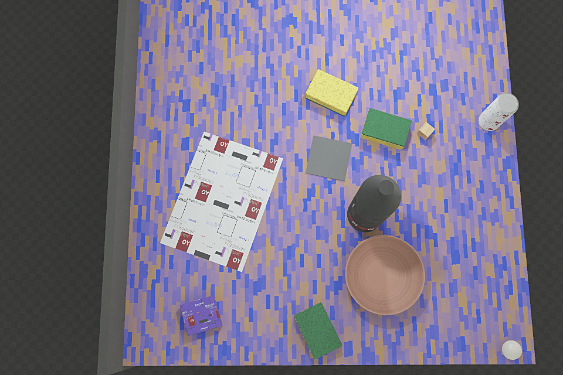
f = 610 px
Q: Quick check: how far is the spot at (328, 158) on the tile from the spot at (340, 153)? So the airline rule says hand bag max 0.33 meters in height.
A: I'd say 0.03 meters.
